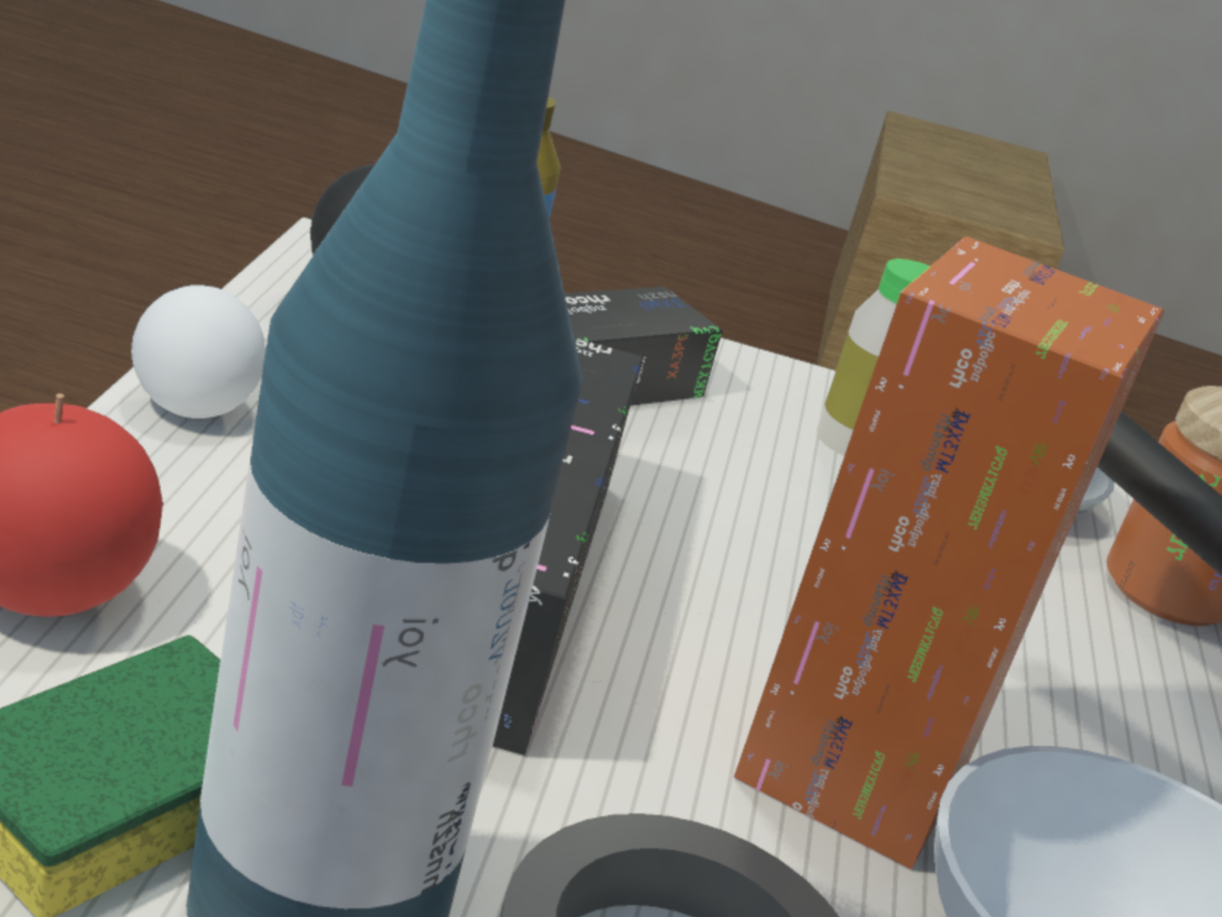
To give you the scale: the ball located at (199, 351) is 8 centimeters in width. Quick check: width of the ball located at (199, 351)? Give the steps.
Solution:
Real size = 8.0 cm (from the question)
So the width is 8.0 cm.
